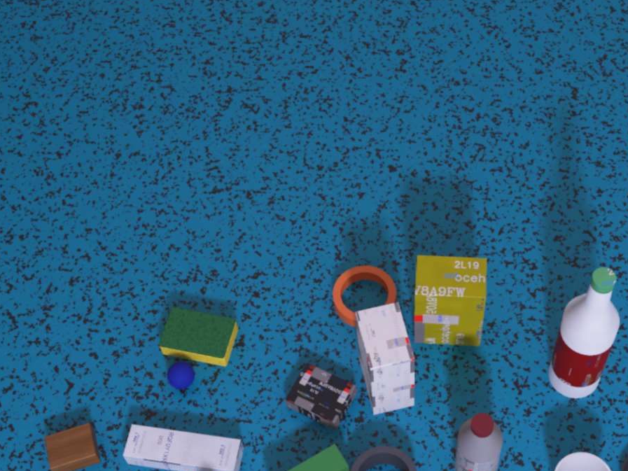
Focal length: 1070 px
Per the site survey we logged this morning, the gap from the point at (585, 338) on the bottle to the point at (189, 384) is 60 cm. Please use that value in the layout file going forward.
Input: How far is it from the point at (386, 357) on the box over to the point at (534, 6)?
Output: Roughly 87 cm.
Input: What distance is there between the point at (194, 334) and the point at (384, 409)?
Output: Roughly 32 cm.
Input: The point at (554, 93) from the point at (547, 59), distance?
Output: Roughly 8 cm.
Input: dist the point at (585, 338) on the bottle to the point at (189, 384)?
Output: 60 cm.
